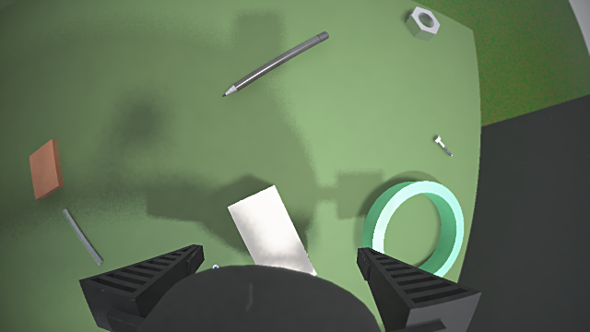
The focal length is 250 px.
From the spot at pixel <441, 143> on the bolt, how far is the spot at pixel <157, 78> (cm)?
27 cm

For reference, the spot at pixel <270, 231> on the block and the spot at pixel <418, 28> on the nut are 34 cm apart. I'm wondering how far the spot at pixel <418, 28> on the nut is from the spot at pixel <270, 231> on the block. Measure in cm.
34 cm

